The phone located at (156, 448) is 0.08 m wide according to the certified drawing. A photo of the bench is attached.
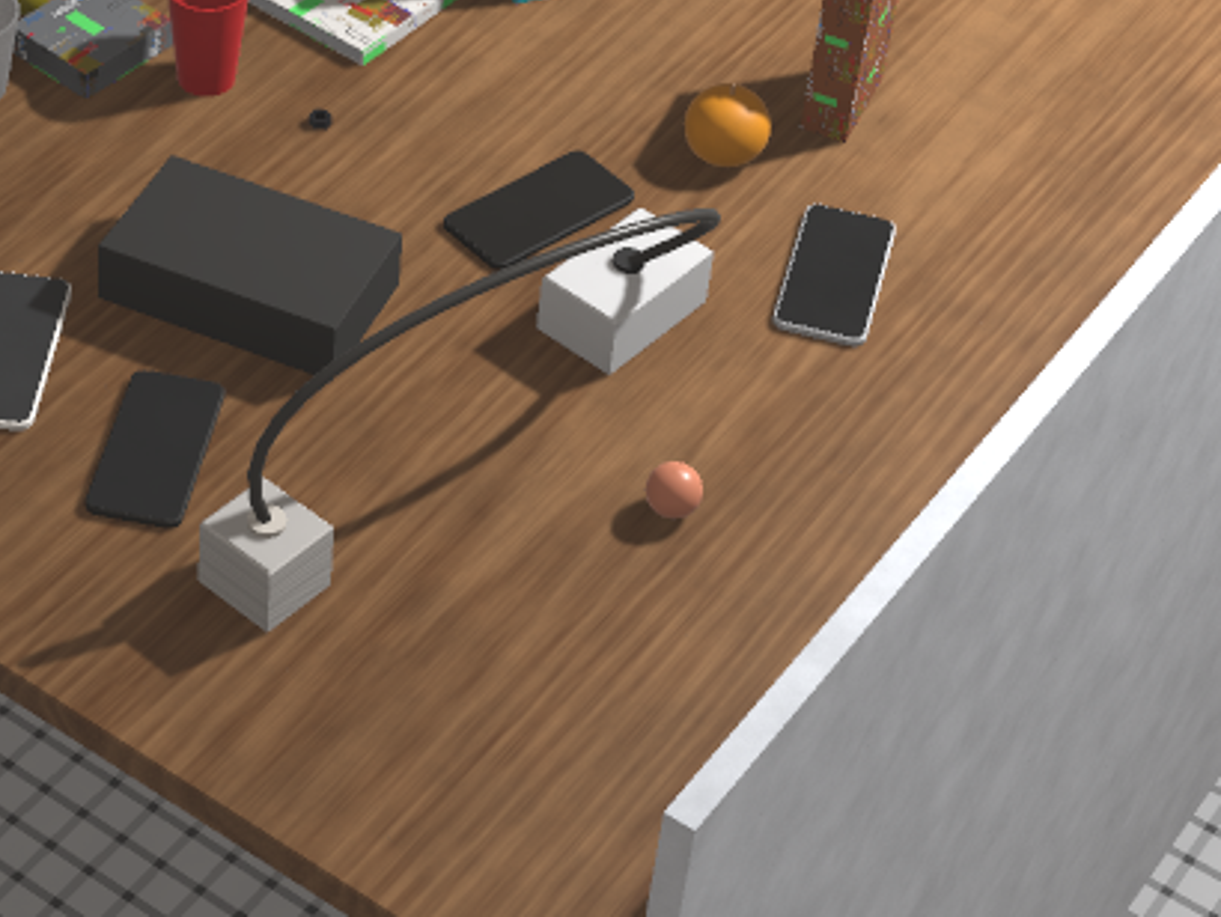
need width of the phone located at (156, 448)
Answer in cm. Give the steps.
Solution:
Actual size = 8.0 cm (from the question)
There's nothing to calculate: the width is 8.0 cm.
